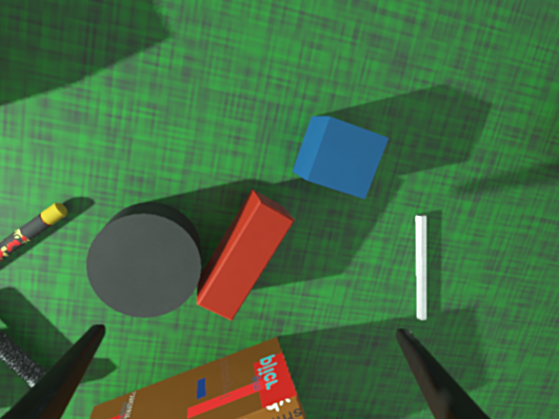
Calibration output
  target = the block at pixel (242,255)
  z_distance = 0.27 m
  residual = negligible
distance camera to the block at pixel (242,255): 0.27 m
